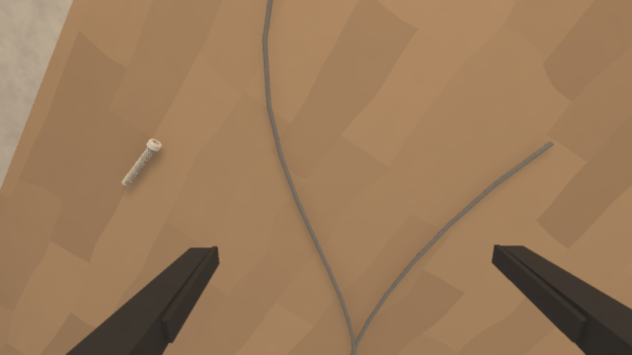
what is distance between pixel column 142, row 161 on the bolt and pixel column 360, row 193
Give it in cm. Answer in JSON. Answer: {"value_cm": 16.8}
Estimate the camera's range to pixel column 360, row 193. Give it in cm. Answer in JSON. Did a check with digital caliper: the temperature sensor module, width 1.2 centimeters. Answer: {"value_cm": 23.6}
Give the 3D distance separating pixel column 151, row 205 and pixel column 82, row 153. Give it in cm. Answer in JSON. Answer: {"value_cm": 6.6}
